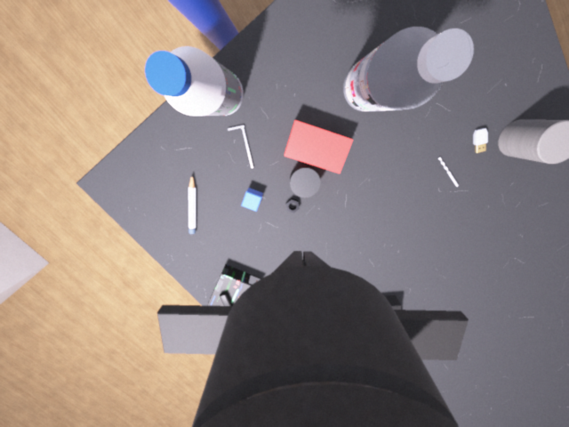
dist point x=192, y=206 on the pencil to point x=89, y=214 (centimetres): 117
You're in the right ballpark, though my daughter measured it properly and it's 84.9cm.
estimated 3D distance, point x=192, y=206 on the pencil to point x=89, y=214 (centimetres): 84.9
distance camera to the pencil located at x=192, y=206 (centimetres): 29.6
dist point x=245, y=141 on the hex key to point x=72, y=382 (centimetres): 158.4
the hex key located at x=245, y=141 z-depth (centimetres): 27.4
